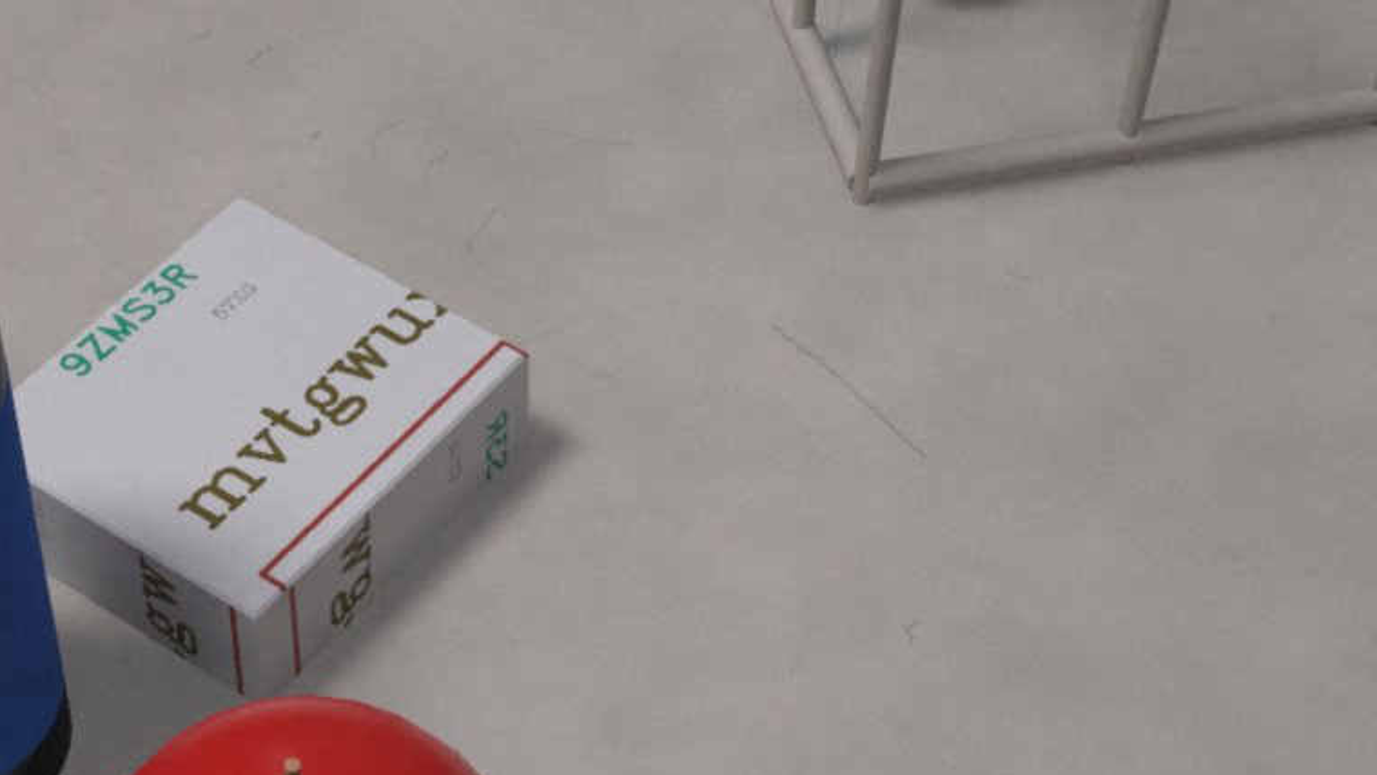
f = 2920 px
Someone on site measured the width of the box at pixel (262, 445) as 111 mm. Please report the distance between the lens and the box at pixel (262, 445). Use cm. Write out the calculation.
Actual span = 11.1 cm (as stated)
Endpoints: (90, 598), (403, 285)
Apparent span = √((403 - 90)² + (598 - 285)²) = 443 px
Distance = focal length × actual span / apparent span = 2920 × 11.1 / 443 = 73.2 cm
